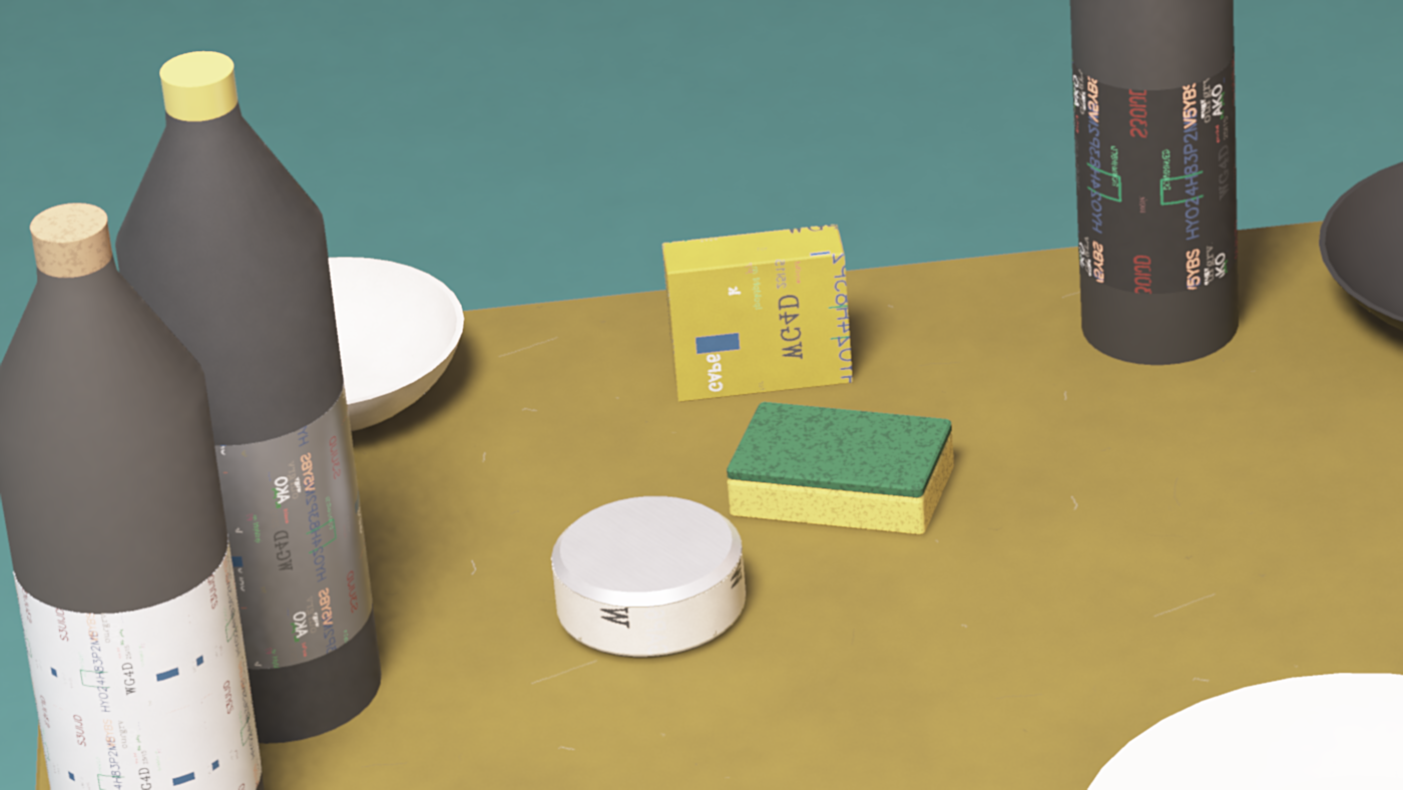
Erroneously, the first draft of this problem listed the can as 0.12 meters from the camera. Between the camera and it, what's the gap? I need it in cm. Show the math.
Physical size: about 8.4 cm
Edge pixels: (554, 586), (743, 567)
Size in the image = sqrt((743 - 554)^2 + (586 - 567)^2) = 190 px
Focal length: about 5080 px
Depth = focal length * physical size / size in the image = 5080 * 8.4 / 190 = 224.6 cm
